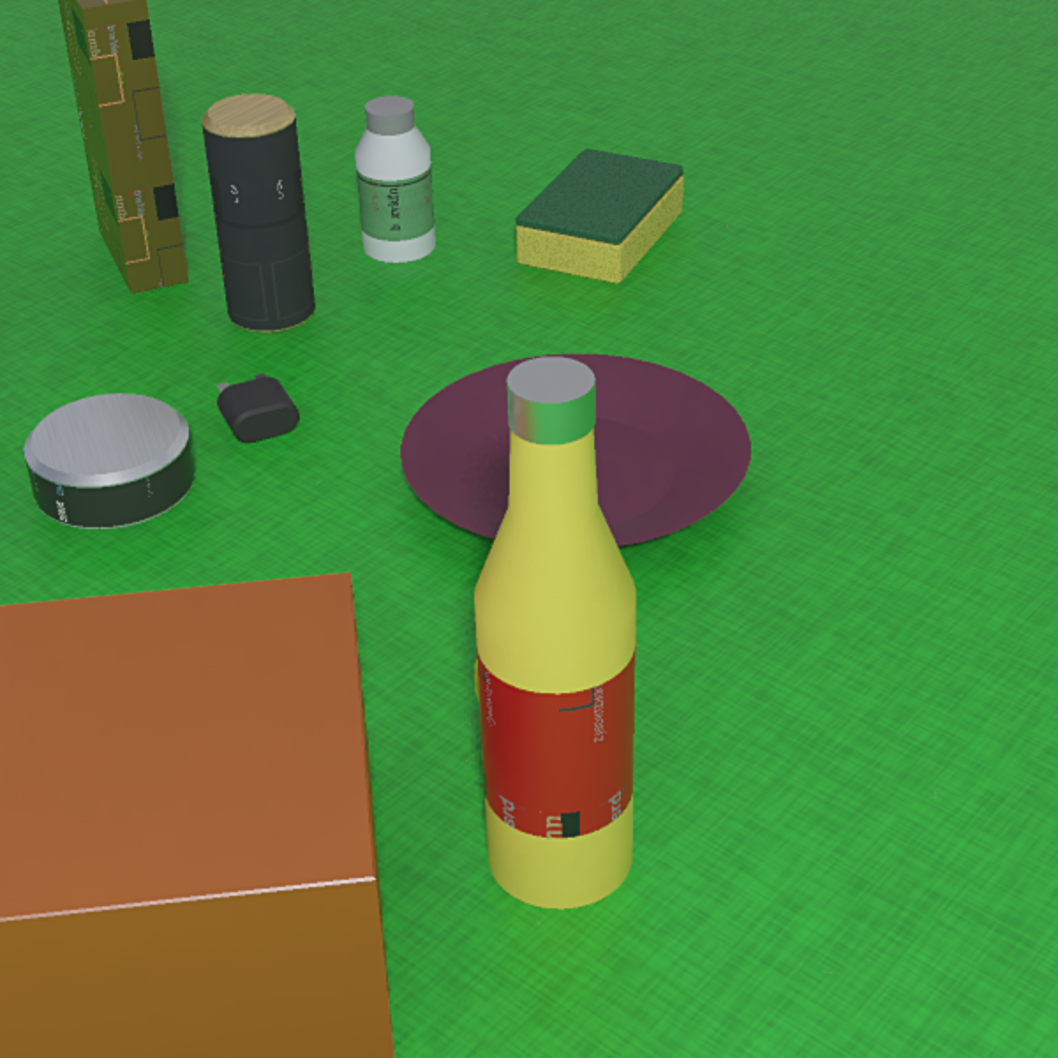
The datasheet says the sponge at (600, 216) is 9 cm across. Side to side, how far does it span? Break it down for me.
True size = 9.0 cm (as stated)
So the width is 9.0 cm.
